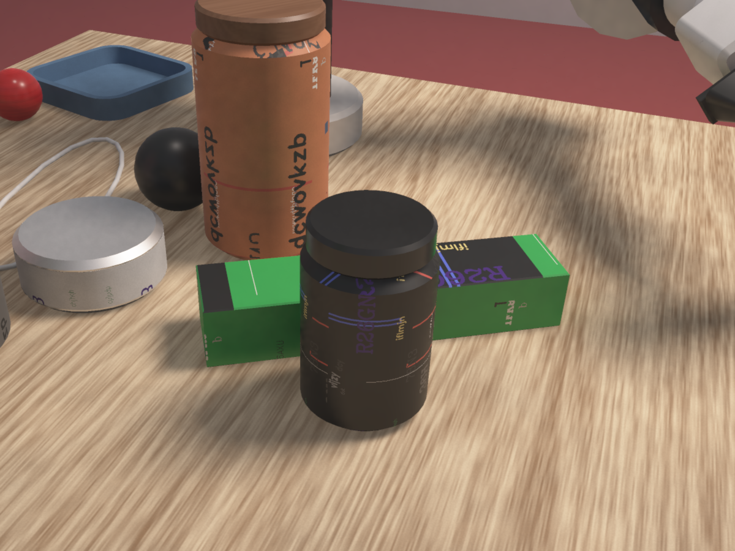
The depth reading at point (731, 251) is 575 mm.
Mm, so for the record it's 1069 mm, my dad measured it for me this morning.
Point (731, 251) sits 1069 mm from the camera.
